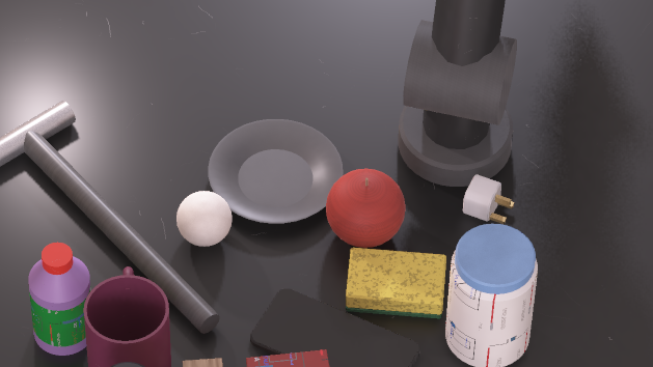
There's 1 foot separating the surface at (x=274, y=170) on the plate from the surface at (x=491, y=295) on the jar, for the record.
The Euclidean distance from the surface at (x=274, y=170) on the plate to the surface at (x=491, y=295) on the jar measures 1 foot.
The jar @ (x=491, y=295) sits 8 feet from the camera.
